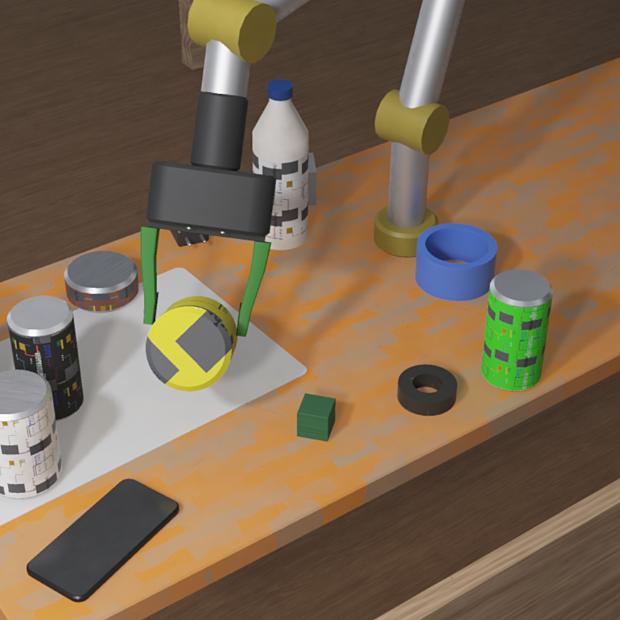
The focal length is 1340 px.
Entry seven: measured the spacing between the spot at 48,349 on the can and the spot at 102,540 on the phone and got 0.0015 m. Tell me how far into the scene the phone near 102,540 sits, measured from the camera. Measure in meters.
1.27 m.
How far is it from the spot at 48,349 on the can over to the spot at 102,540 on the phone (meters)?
About 0.21 m, going by the photo. Is 0.0015 m a typo?
